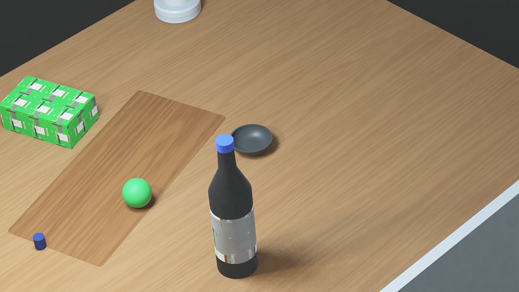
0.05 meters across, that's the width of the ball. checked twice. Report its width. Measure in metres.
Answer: 0.05 meters
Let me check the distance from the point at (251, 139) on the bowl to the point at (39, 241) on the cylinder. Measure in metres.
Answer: about 0.44 meters
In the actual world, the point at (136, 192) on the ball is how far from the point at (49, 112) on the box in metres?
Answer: about 0.27 meters
